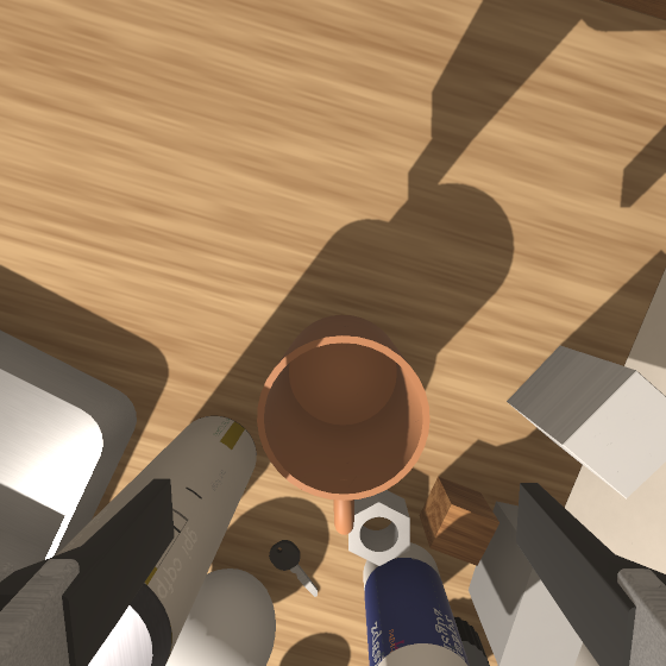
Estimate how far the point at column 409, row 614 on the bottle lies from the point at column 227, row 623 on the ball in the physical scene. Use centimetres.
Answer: 10.2 centimeters
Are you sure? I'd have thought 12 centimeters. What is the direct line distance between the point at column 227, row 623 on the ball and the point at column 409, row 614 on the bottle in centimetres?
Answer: 10.2 centimeters
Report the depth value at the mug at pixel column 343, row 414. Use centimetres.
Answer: 24.2 centimeters
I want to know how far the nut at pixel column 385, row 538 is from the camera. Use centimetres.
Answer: 24.9 centimeters
